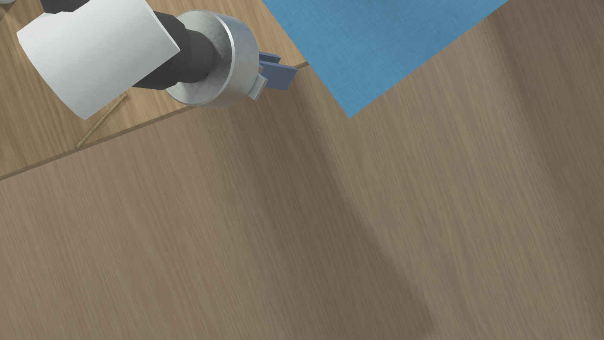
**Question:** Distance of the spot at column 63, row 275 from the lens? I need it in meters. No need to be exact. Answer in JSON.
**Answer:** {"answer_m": 1.74}

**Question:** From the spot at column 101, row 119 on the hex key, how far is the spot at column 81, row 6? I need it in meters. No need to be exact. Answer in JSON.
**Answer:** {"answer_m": 0.39}

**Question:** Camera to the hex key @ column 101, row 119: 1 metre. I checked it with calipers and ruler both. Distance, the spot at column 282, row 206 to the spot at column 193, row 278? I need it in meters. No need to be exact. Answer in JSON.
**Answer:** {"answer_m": 0.22}

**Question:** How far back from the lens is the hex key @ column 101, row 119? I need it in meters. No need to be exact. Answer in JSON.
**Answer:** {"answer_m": 1}

